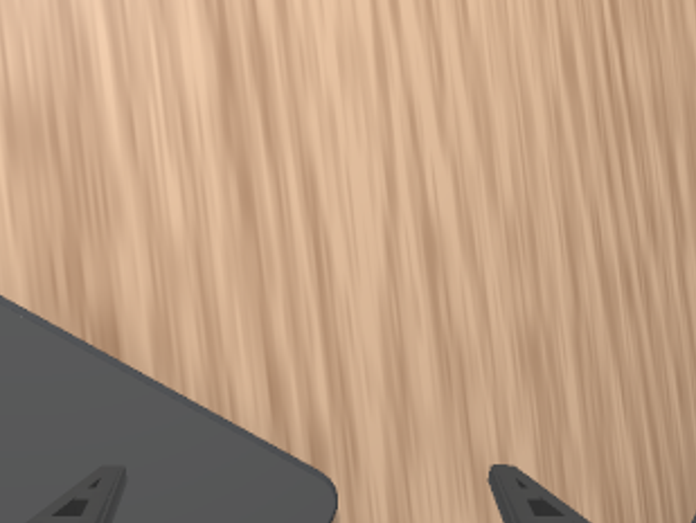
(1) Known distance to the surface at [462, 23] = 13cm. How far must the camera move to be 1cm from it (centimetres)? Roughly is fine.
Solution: It works out to 12cm.
